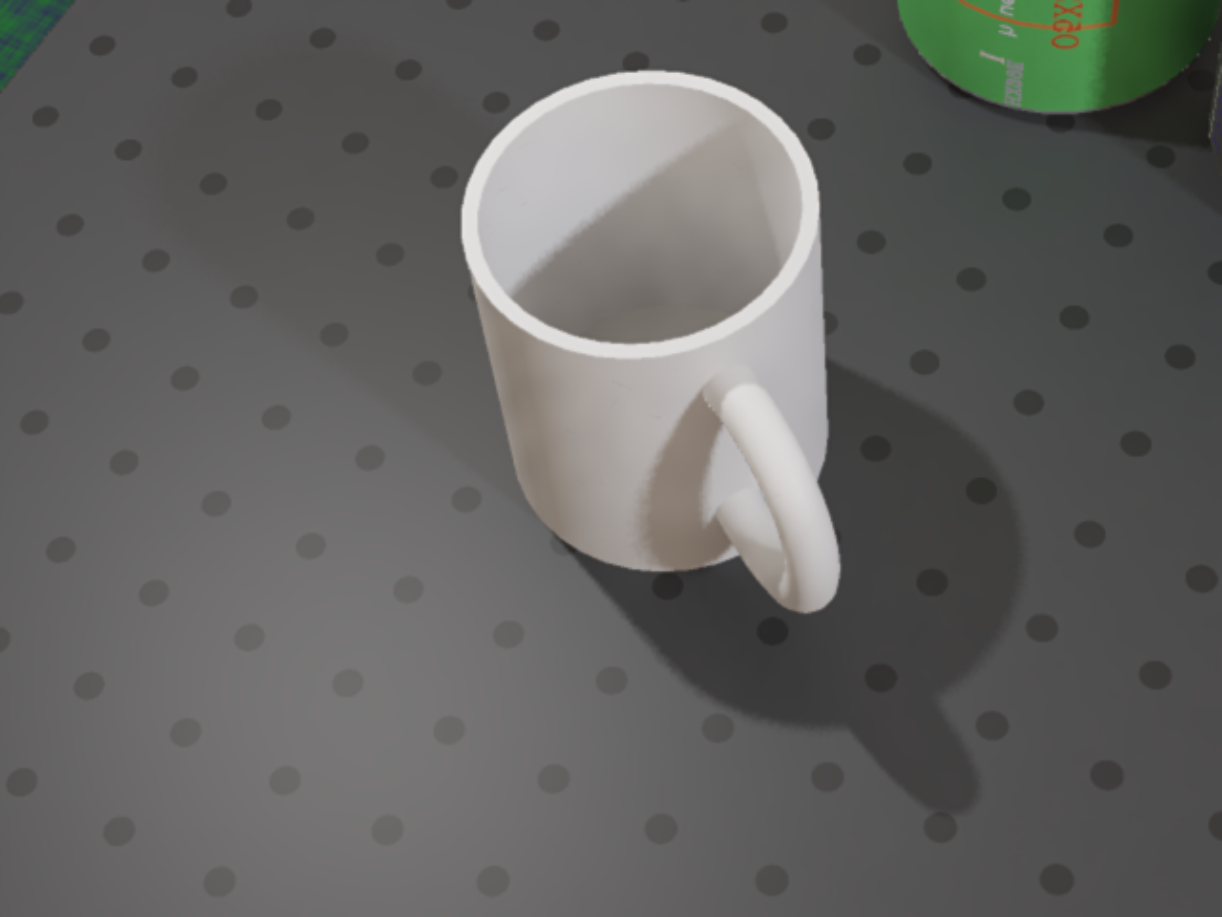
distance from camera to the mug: 550 mm
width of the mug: 65 mm
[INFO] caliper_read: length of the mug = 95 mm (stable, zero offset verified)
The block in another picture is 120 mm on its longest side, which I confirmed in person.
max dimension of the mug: 95 mm
